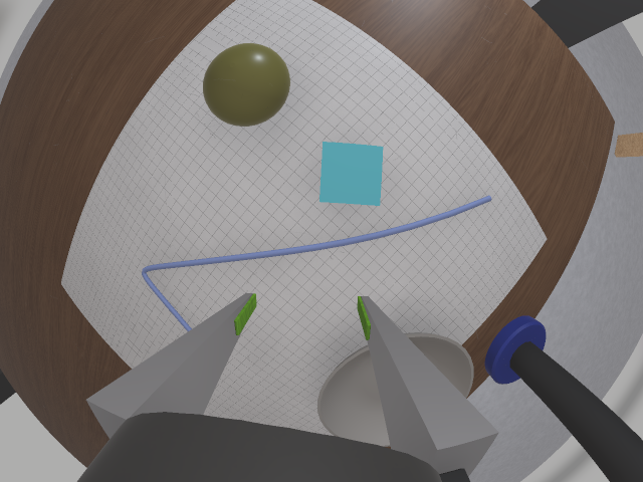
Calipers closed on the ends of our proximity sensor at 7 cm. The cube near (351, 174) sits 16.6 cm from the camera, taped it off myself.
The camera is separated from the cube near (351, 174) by 16.6 cm.
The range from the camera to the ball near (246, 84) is 13.6 cm.
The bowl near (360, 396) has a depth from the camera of 23.9 cm.
